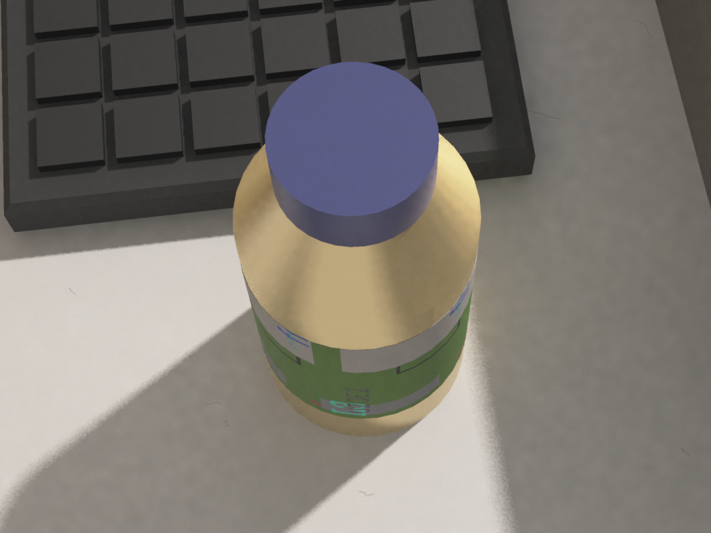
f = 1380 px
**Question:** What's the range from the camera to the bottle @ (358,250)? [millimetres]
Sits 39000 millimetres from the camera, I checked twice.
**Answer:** That 39000 millimetres doesn't fit this picture. I'd estimate 245 millimetres.

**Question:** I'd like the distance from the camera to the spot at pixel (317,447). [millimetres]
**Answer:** Roughly 323 millimetres from the viewpoint.

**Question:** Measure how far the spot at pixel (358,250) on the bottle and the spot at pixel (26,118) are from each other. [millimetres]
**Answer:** 132 millimetres

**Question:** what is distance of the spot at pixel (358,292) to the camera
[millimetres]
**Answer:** About 251 millimetres.

